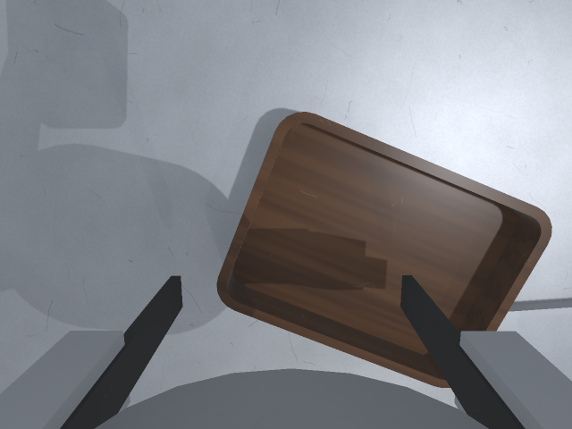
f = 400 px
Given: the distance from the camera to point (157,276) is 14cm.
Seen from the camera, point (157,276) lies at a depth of 14cm.
